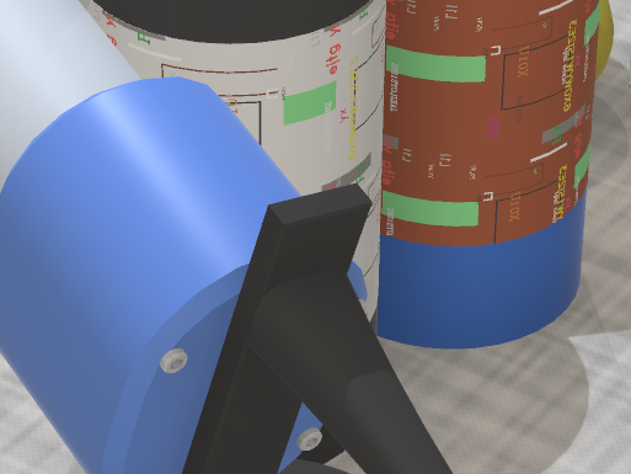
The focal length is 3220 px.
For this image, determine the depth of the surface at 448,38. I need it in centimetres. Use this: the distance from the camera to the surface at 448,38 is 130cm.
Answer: 130cm
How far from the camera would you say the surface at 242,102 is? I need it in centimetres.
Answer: 120.7cm
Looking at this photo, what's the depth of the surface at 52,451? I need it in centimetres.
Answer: 132.9cm
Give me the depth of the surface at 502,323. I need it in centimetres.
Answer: 138.6cm
